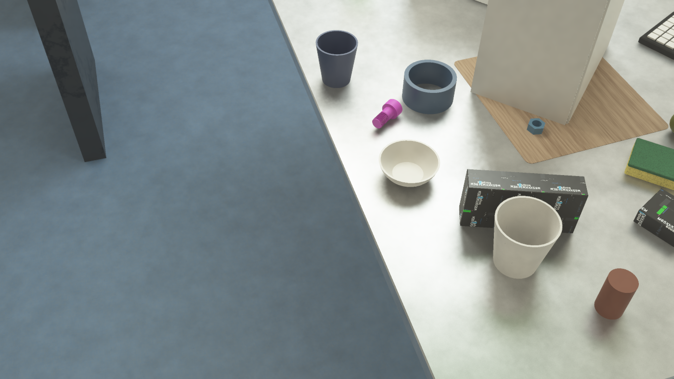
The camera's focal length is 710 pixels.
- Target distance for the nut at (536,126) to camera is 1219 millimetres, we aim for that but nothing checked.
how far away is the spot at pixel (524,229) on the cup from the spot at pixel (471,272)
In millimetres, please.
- They're about 100 millimetres apart.
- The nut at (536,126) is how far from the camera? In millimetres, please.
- The depth is 1213 millimetres.
